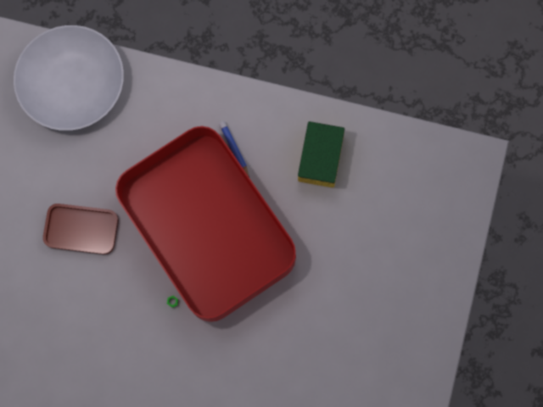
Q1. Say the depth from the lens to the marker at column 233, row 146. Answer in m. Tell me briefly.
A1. The depth is 1.65 meters.

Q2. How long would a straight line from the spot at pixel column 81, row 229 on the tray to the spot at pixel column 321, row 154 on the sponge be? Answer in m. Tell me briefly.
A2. 0.39 meters or so.

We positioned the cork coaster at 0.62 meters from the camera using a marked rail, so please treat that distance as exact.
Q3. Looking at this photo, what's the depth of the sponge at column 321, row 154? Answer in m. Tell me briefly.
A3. It's roughly 1.62 meters from the lens.

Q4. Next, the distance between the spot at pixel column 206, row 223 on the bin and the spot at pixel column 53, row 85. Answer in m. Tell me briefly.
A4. Around 0.34 meters, point to point.

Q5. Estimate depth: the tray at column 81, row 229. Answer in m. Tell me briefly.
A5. Roughly 1.64 meters from the viewpoint.

